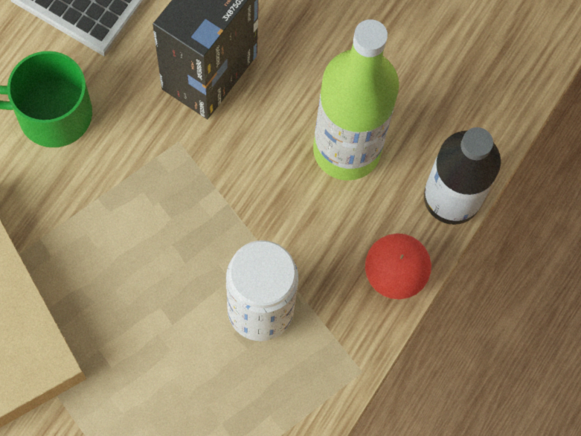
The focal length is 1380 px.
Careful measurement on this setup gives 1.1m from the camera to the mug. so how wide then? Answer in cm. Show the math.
Depth = 110.0 cm, as given
Opposite edges: (13, 69), (87, 127)
Apparent size = √((87 − 13)² + (127 − 69)²) = 94 px
True size = depth × apparent size ÷ focal length = 110.0 × 94 ÷ 1380 = 7.5 cm
